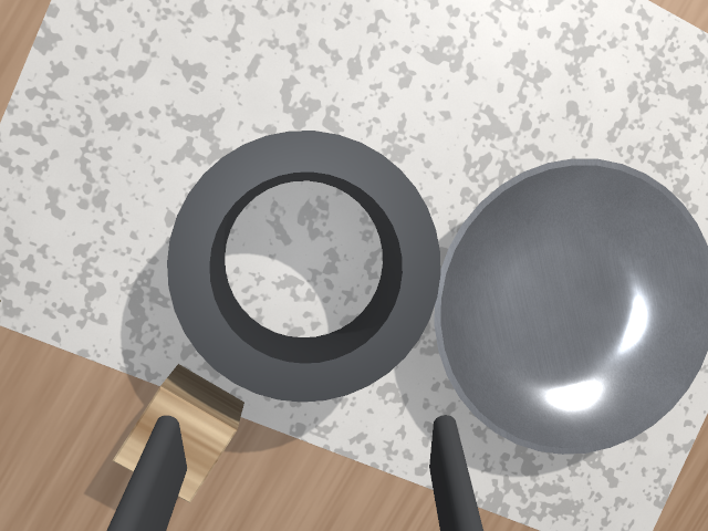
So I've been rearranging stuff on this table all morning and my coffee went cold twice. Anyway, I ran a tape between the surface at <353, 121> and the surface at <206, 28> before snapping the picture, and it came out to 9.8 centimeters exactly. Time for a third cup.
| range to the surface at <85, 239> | 30.6 centimeters |
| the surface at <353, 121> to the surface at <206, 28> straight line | 9.8 centimeters |
